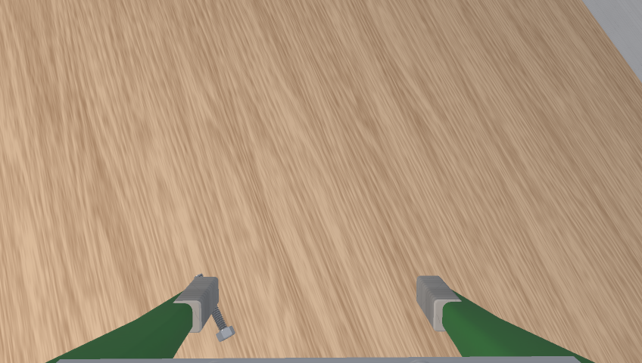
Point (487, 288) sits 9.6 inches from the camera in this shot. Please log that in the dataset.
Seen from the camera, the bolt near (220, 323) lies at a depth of 7.5 inches.
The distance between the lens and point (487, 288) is 9.6 inches.
